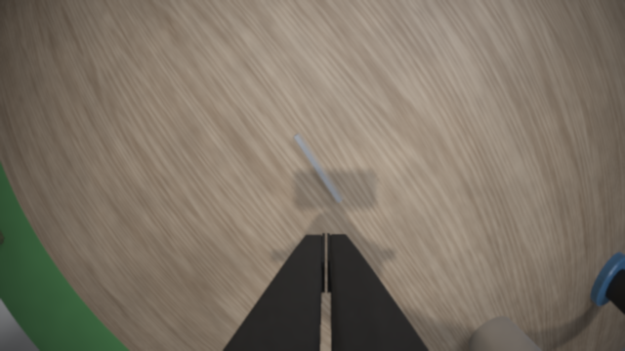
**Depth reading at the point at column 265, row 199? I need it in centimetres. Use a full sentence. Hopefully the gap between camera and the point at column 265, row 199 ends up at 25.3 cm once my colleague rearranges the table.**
The distance from the camera to the point at column 265, row 199 is 22.5 centimetres.

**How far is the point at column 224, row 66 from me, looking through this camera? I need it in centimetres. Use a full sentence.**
The range from the camera to the point at column 224, row 66 is 19.9 centimetres.

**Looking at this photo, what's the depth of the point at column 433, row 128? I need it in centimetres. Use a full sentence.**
The depth at the point at column 433, row 128 is 20.1 centimetres.

